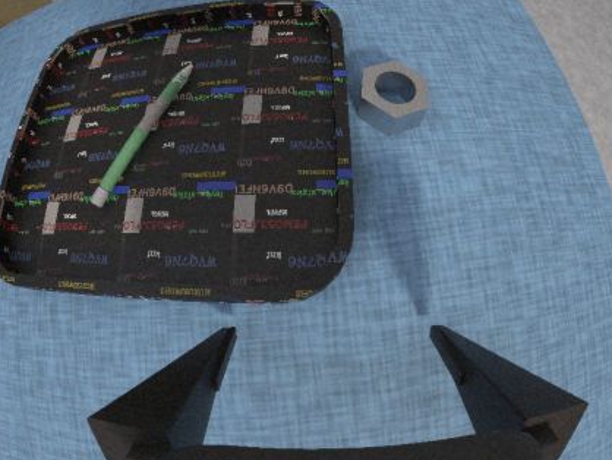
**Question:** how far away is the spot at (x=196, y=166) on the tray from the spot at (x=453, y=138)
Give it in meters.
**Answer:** 0.128

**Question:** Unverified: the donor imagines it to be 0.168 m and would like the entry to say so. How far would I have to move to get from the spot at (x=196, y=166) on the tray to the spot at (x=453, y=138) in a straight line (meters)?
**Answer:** 0.128

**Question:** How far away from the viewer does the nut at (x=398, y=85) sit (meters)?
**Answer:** 0.165

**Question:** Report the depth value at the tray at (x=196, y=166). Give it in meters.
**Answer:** 0.159

